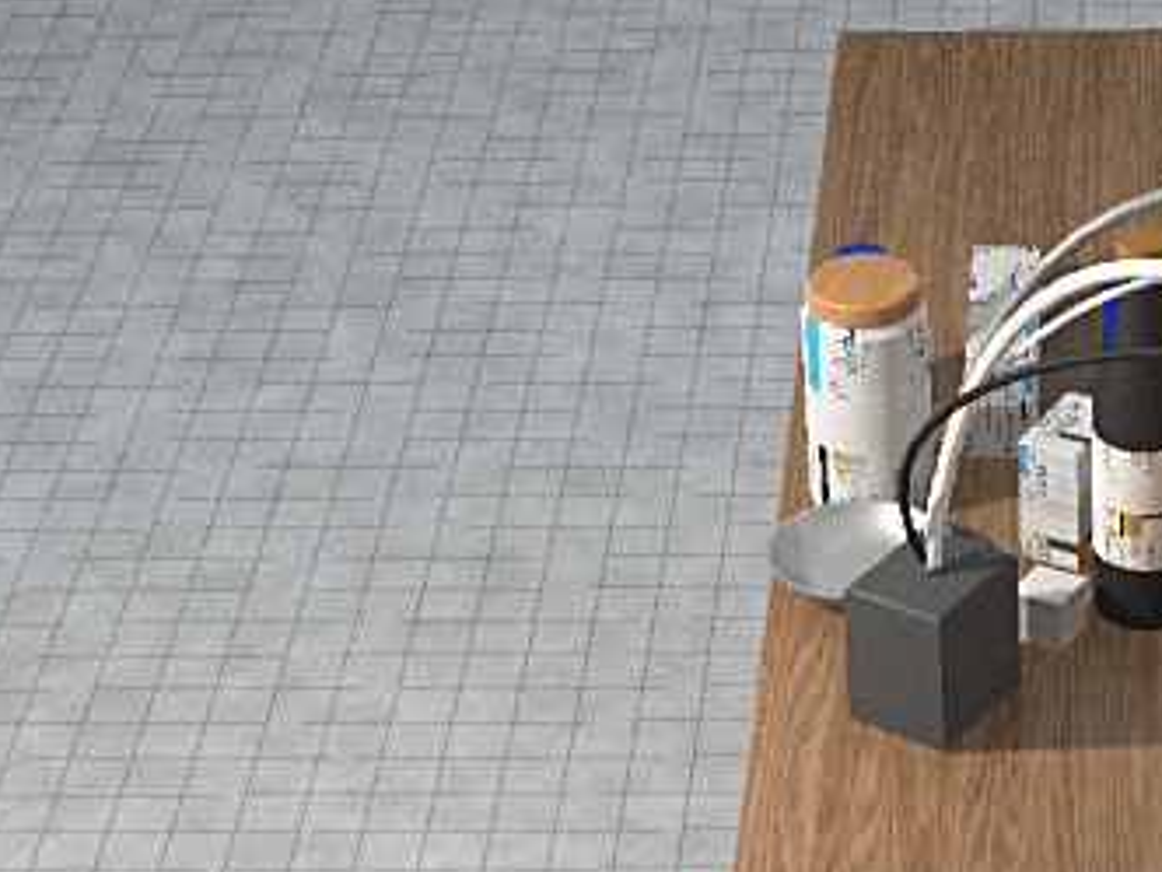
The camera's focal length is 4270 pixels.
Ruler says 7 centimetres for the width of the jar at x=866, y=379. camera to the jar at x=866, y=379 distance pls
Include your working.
Actual span = 7.0 cm, as given
Edges: (805, 380), (930, 373)
Span in the image = √((930 − 805)² + (380 − 373)²) = 125 px
Distance = focal length × actual span ÷ span in the image = 4270 × 7.0 ÷ 125 = 239.1 cm
